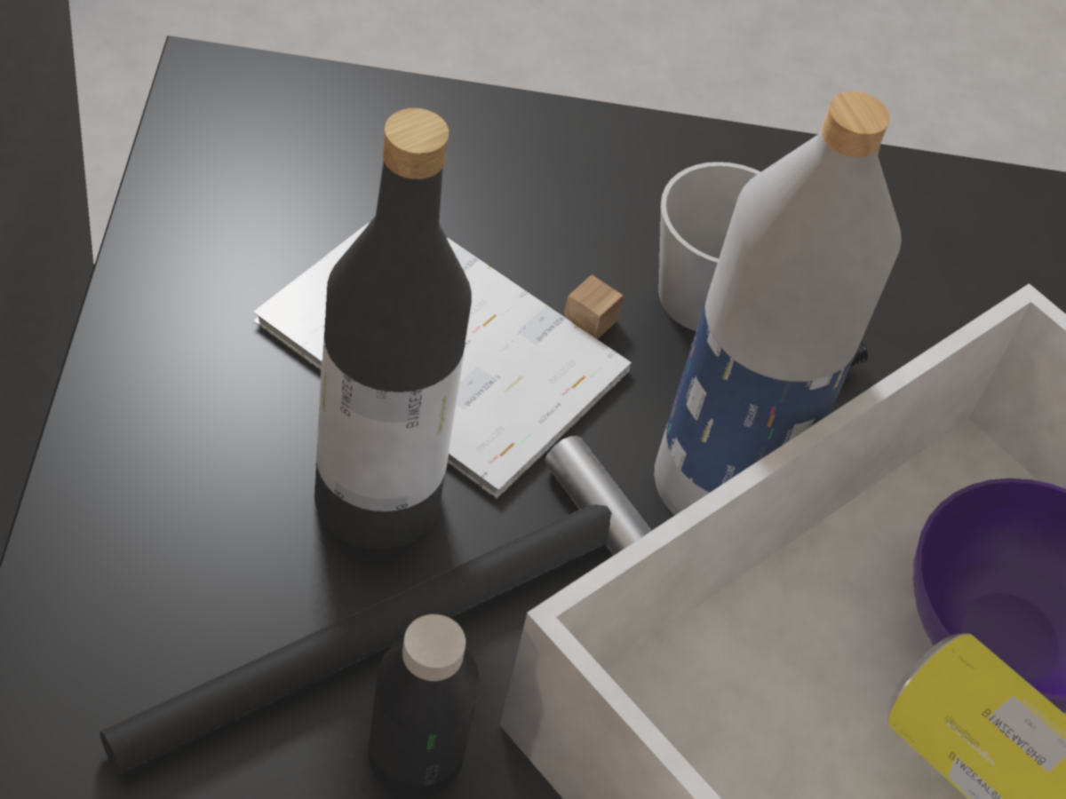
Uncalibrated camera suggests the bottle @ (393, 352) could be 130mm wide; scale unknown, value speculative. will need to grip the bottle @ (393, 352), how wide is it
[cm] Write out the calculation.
Distance from the camera: about 91.7 cm
Edge pixels: (324, 324), (466, 333)
Apparent span = sqrt((466 - 324)^2 + (333 - 324)^2) = 142 px
Focal length: about 1770 px
Real span = distance from the camera * apparent span / focal length = 91.7 * 142 / 1770 = 7.4 cm
